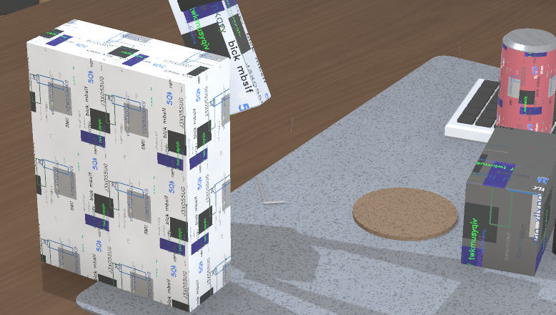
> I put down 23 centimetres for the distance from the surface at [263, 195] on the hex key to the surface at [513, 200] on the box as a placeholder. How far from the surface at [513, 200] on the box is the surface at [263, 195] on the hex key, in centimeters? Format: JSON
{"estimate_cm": 26}
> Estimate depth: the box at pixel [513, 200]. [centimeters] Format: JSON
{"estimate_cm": 130}
